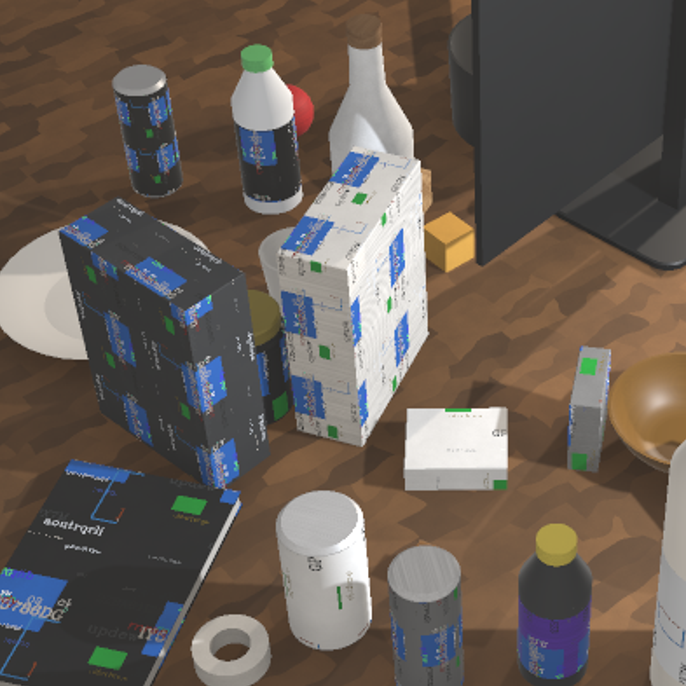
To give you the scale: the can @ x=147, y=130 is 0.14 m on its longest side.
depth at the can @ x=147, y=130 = 1.7 m
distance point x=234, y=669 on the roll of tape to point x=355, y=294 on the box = 0.32 m
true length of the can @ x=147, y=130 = 0.14 m
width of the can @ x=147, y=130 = 0.05 m
